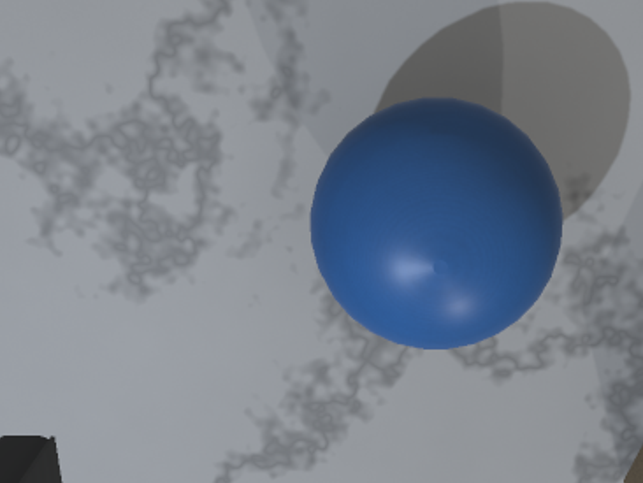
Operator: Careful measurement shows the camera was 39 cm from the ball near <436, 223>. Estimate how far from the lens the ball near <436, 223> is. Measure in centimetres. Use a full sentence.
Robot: In camera coordinates, the ball near <436, 223> has a depth of 39 cm.
